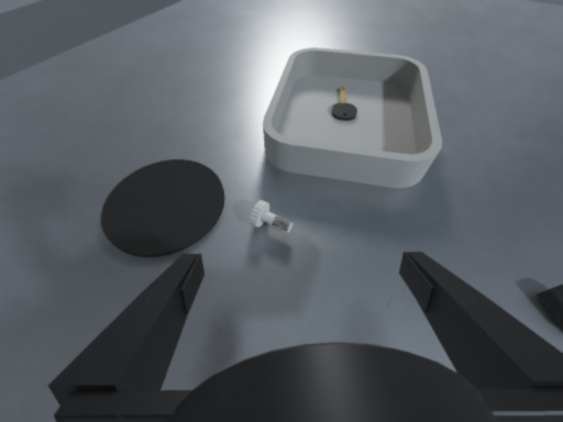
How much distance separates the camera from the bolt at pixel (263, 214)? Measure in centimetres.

18.7

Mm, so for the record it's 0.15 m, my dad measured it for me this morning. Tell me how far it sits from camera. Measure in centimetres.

15

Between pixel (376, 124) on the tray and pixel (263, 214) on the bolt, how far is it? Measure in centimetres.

12.8

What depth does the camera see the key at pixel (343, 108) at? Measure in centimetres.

21.8

